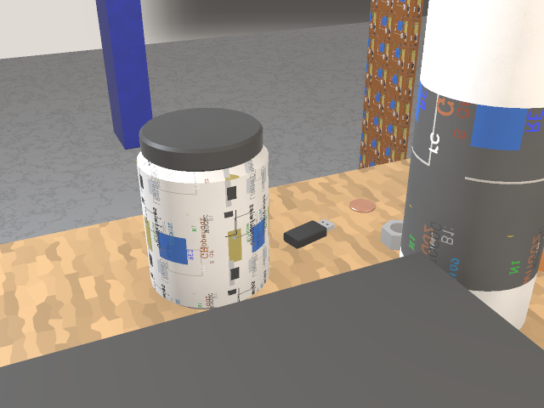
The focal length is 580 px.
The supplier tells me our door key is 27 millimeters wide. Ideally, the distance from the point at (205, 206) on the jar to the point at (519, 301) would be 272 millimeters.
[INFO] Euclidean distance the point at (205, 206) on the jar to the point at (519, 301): 204 millimeters
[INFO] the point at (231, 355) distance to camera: 282 millimeters
